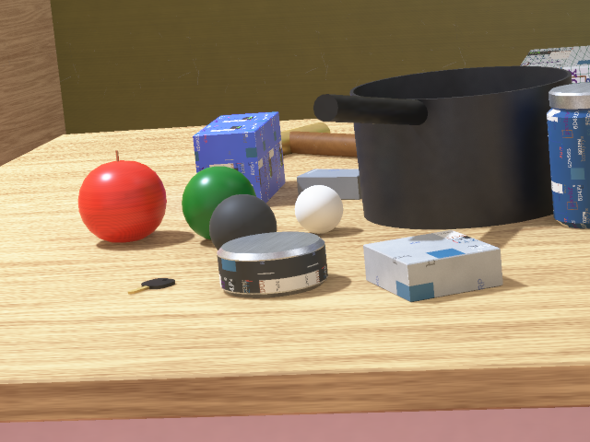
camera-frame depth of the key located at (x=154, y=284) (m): 1.47
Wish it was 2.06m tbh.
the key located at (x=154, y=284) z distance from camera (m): 1.47
